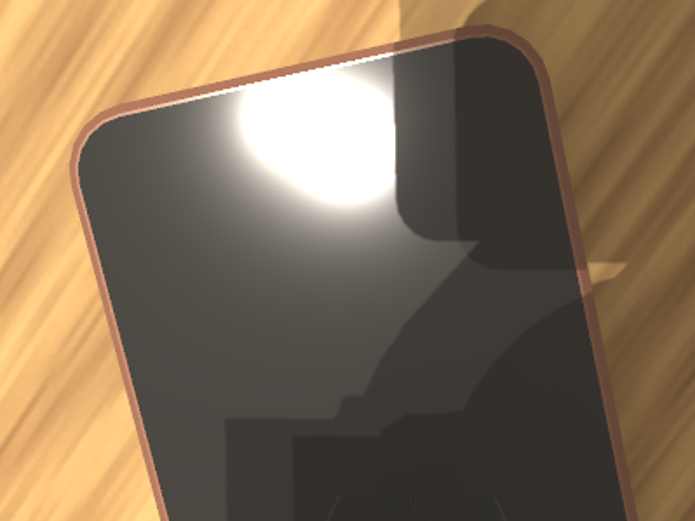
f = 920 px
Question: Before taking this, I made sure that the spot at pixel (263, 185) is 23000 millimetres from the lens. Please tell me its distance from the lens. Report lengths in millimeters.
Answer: It looks closer to 142 millimetres, so I'd double-check that 23000 millimetres.

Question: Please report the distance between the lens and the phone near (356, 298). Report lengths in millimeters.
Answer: The camera is 144 millimetres from the phone near (356, 298).

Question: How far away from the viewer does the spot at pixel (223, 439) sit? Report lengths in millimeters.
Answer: Close to 149 millimetres.

